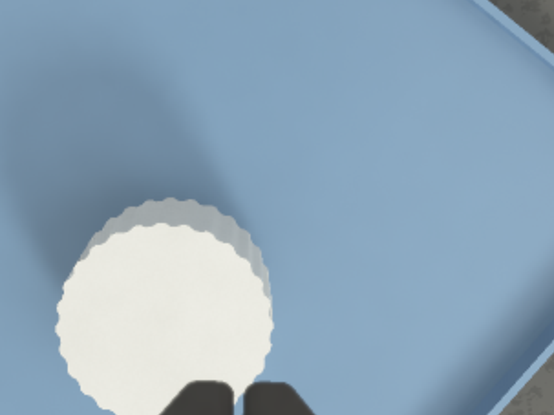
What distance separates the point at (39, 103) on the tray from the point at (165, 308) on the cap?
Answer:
6.7 centimeters
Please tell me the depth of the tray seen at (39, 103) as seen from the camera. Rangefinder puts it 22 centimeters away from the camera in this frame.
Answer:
22 centimeters
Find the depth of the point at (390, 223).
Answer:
23.3 centimeters
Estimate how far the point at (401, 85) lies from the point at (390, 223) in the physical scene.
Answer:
4 centimeters
